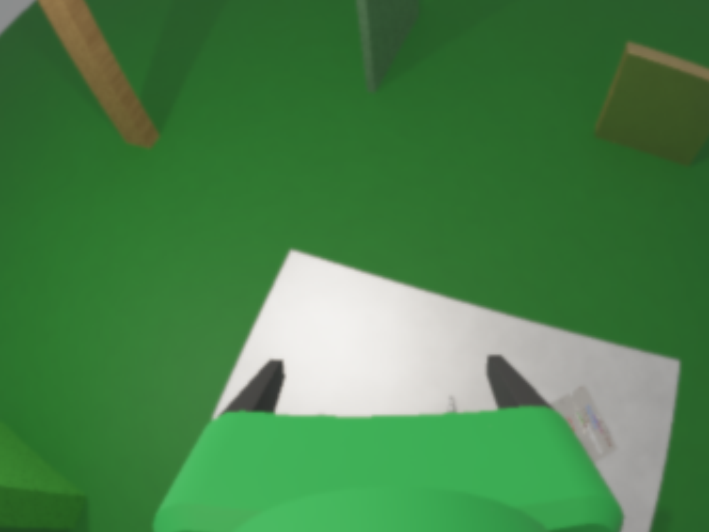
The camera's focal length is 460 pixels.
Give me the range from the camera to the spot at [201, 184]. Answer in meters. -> It's roughly 1.856 meters from the lens.
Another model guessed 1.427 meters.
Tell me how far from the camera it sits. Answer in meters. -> 1.856 meters.
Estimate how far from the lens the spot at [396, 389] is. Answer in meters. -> The depth is 0.502 meters.
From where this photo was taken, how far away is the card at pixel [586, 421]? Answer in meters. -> Looks like 0.454 meters.
